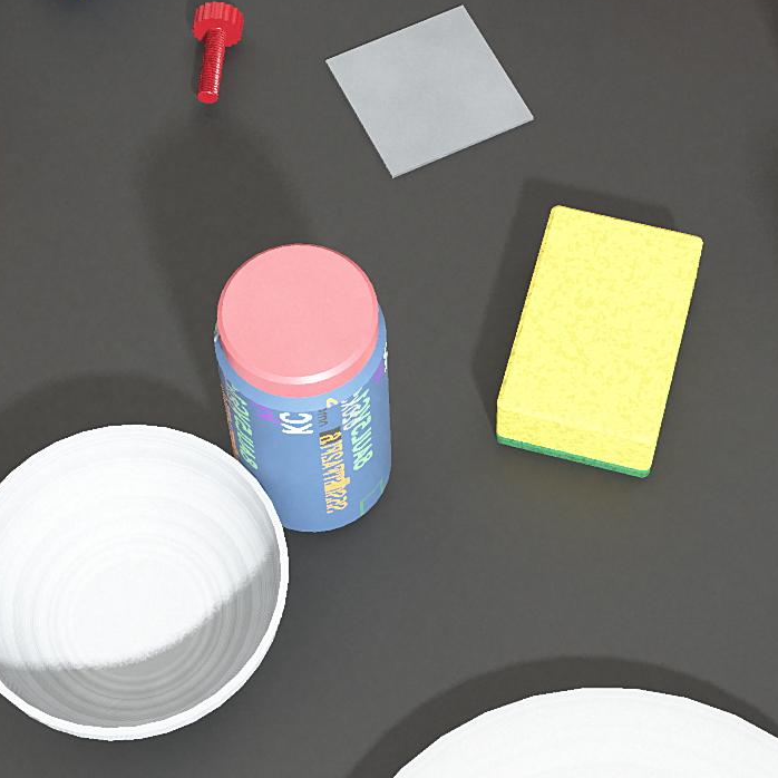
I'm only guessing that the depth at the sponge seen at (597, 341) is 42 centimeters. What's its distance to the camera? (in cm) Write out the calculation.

True span ≈ 10.9 cm
Endpoints: (568, 458), (625, 221)
Apparent span = √((625 − 568)² + (458 − 221)²) = 244 px
Focal length ≈ 2230 px
Distance from the camera = focal length × true span ÷ apparent span = 2230 × 10.9 ÷ 244 = 99.6 cm
